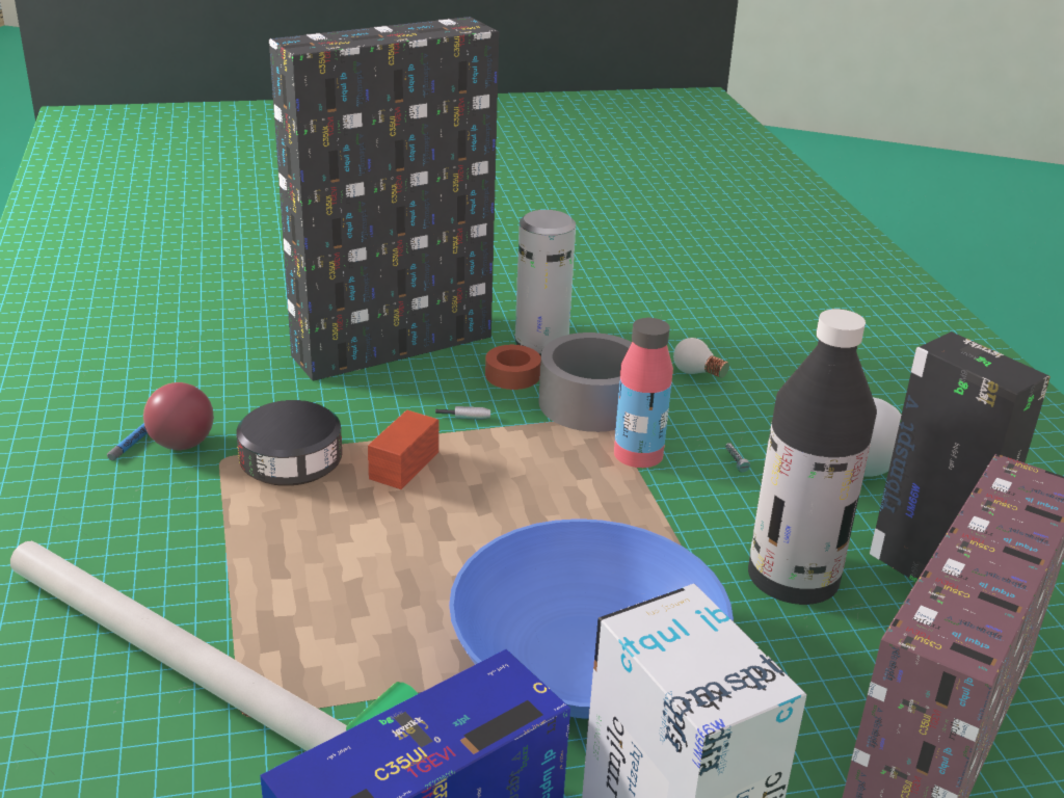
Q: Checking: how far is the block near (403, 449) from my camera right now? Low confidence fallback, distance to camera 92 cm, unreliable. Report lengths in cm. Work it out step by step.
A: Real span: about 4.3 cm
Opposite edges: (385, 430), (422, 467)
Apparent span = sqrt((422 - 385)^2 + (467 - 430)^2) = 52 px
Focal length: about 1240 px
Depth = focal length * real span / apparent span = 1240 * 4.3 / 52 = 102.5 cm
